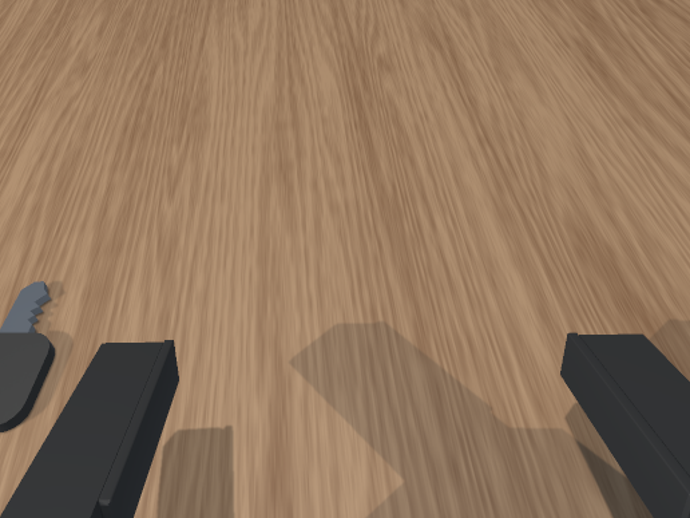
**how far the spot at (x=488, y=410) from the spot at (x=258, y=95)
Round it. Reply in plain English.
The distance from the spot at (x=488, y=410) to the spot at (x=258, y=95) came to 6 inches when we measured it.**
I'll go with the given 6 inches.

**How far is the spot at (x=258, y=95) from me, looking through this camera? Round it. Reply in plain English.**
Depth: 9 inches.

